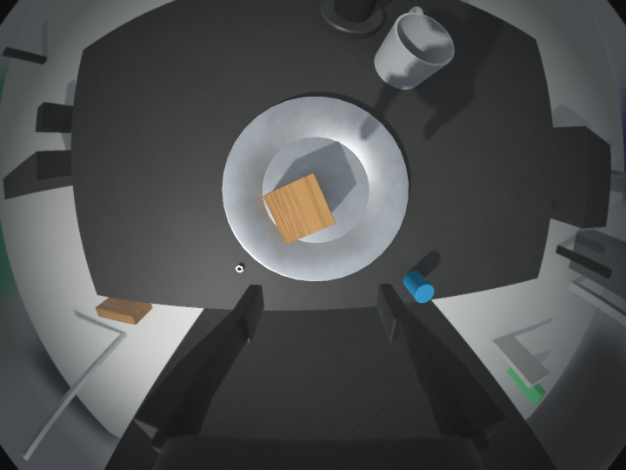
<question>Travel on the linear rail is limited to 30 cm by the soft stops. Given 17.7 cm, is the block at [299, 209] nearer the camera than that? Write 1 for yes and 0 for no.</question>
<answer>0</answer>
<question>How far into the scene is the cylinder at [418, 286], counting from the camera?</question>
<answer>28.7 cm.</answer>
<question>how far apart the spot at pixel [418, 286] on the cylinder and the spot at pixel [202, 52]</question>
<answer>45.3 cm.</answer>
